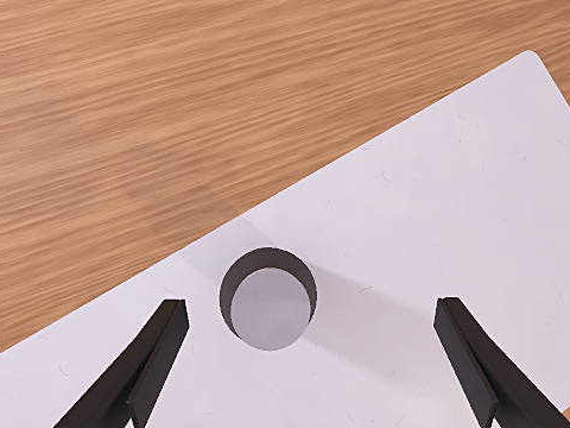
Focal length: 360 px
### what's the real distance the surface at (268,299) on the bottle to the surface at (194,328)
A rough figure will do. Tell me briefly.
Roughly 5 inches.

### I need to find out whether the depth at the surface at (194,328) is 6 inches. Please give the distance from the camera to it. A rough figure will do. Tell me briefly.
Somewhere near 10 inches.

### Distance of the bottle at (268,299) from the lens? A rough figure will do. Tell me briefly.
Close to 5 inches.

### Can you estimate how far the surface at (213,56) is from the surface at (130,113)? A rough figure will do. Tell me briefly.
Roughly 3 inches.

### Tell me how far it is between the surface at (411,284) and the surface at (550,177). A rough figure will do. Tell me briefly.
Estimated: 6 inches.

